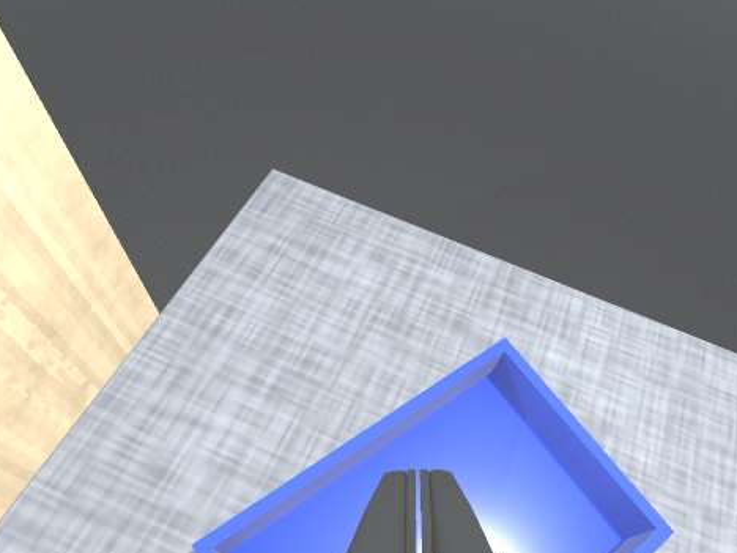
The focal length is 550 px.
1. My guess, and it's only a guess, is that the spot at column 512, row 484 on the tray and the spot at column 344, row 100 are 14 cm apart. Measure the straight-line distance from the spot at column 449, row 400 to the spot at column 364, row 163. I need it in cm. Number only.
109
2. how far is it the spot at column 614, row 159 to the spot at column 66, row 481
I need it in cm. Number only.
148
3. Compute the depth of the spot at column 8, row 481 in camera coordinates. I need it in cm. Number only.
75
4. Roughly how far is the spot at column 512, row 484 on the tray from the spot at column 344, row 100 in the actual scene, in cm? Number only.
133
